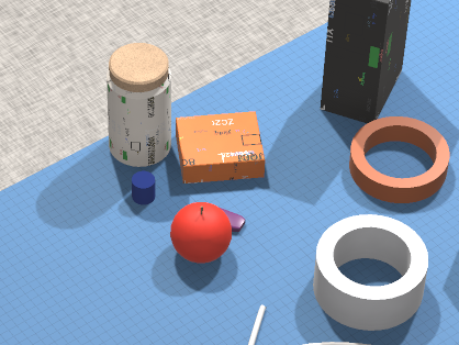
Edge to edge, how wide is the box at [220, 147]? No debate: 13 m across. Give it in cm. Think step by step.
13 m can't be right, so I'll go by the picture.
Distance ≈ 197.9 cm
Edge pixels: (178, 150), (261, 144)
Size in the image = √((261 - 178)² + (150 - 144)²) = 83 px
Focal length ≈ 1890 px
True size = distance × size in the image / focal length = 197.9 × 83 / 1890 = 8.7 cm
